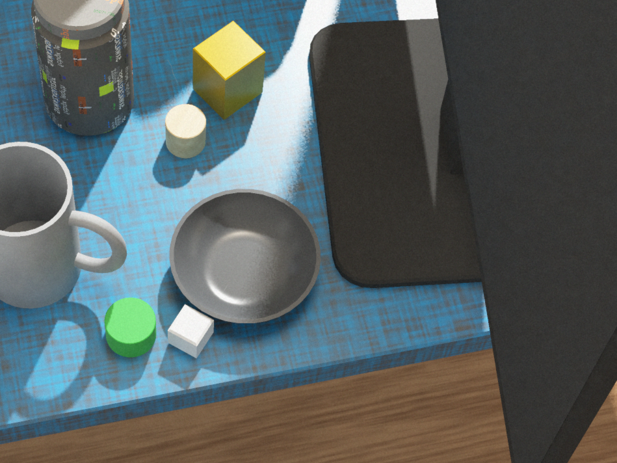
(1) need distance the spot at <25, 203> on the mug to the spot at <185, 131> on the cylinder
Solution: 12.5 centimeters
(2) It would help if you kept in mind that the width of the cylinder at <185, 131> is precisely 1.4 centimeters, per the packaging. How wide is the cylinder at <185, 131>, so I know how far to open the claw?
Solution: 1.4 centimeters
